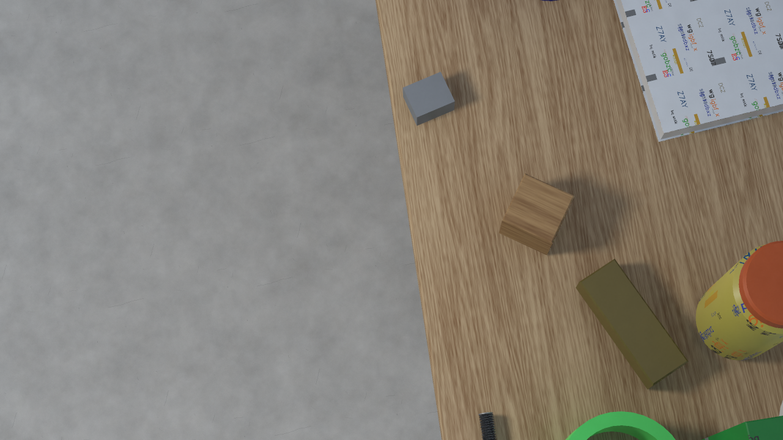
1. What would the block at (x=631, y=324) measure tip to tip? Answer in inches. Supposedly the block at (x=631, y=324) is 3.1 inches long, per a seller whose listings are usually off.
3.9 inches, roughly.
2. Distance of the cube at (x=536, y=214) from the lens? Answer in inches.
40.1 inches.
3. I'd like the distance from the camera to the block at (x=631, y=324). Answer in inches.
About 39.9 inches from the camera.
